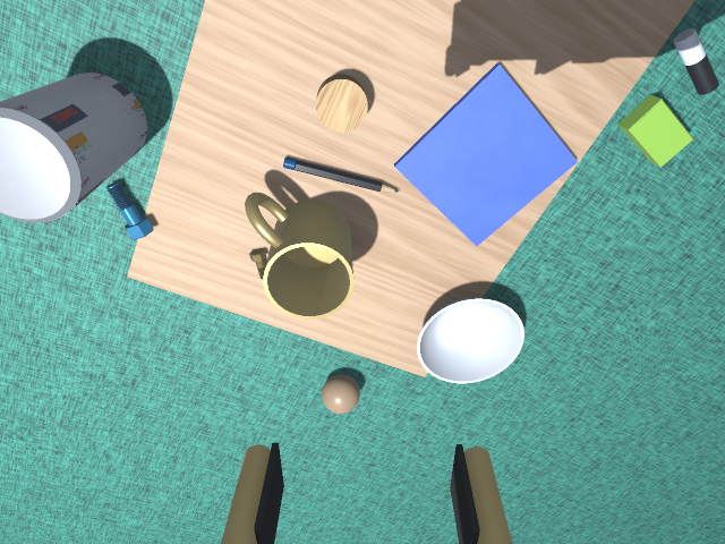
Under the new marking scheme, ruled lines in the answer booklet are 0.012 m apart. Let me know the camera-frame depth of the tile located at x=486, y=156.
0.393 m
